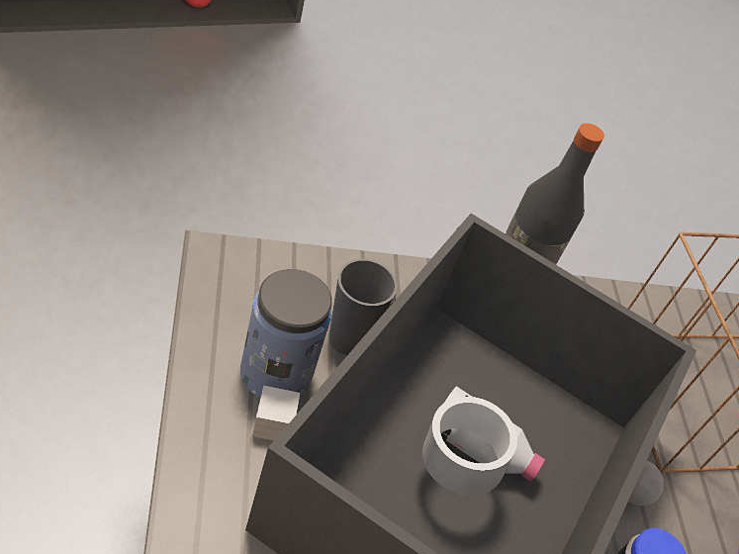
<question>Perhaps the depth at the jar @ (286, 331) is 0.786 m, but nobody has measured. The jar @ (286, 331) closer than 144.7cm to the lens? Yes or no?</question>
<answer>Yes.</answer>
